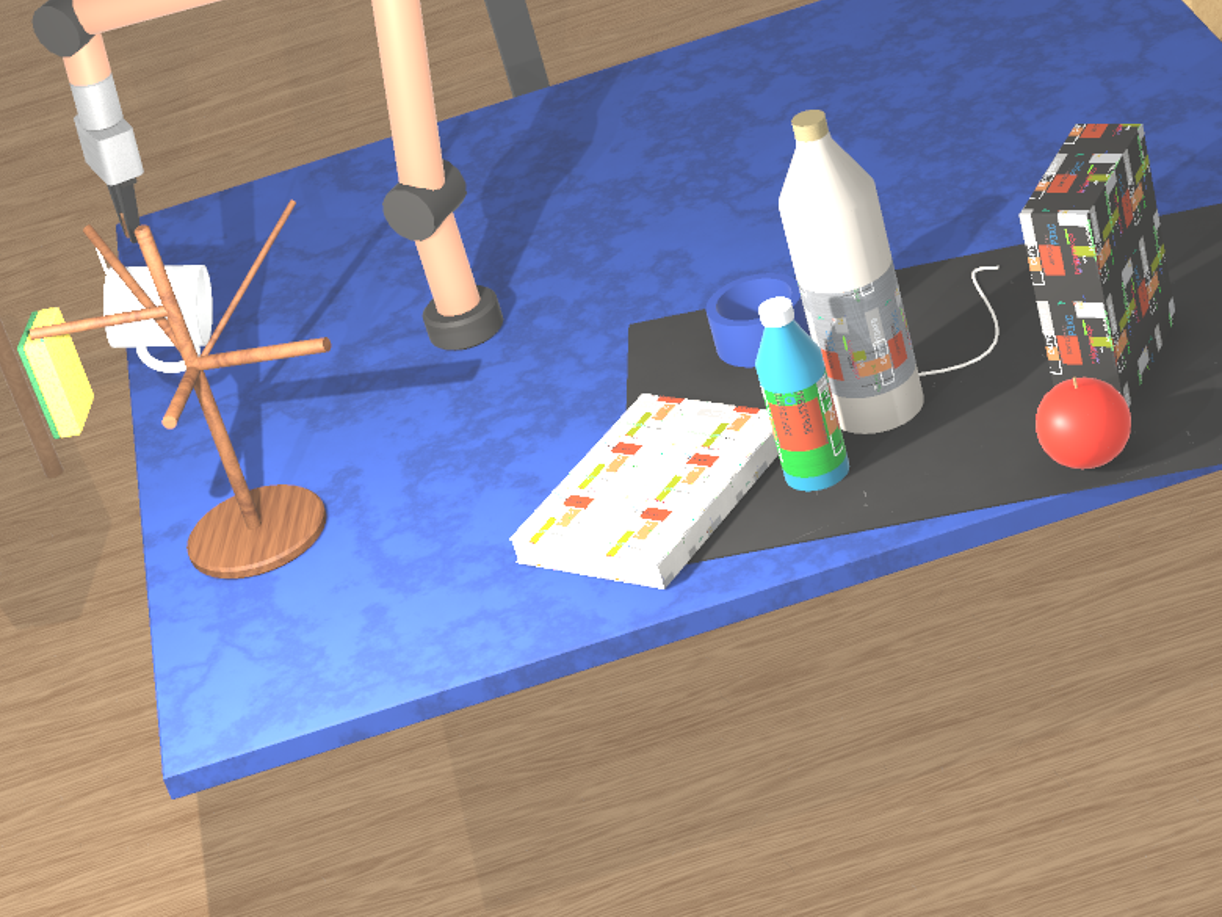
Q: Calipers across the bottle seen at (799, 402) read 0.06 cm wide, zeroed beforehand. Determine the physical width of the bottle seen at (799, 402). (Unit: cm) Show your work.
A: 0.06 cm can't be right, so I'll go by the picture.
Depth ~ 263.0 cm
Endpoints: (764, 401), (830, 385)
Span in pixels = sqrt((830 - 764)**2 + (401 - 385)**2) = 68 px
Focal length ~ 2940 px
Physical span = depth * span in pixels / focal length = 263.0 * 68 / 2940 = 6.1 cm
